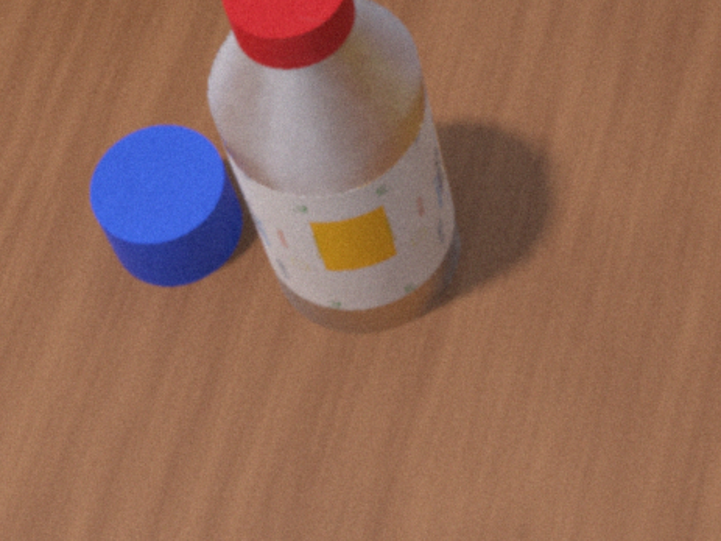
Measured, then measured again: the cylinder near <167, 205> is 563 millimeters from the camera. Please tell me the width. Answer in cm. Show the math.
Depth ≈ 56.3 cm (your figure)
Edge pixels: (106, 236), (225, 176)
Apparent span = √((225 − 106)² + (236 − 176)²) = 133 px
Focal length ≈ 1990 px
Real span = depth × apparent span ÷ focal length = 56.3 × 133 ÷ 1990 = 3.8 cm
